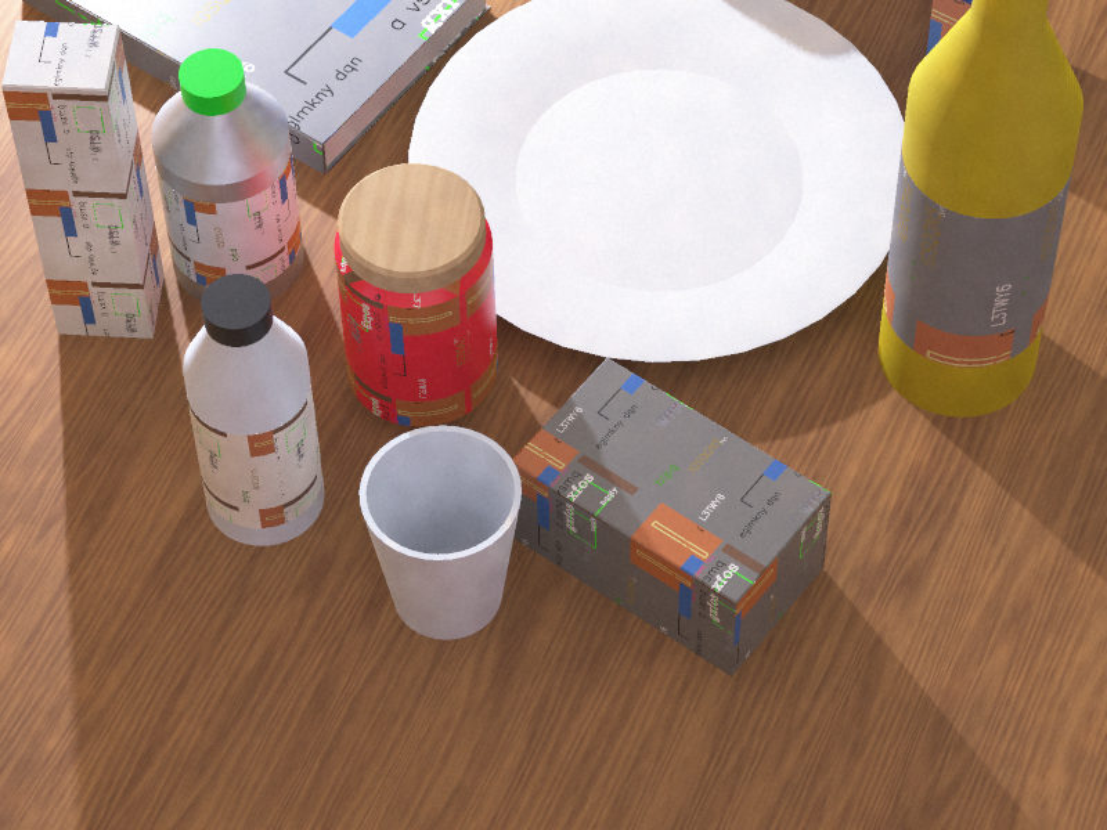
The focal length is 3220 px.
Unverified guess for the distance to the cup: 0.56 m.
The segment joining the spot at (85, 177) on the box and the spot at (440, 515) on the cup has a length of 0.22 m.
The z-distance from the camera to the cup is 1.47 m.
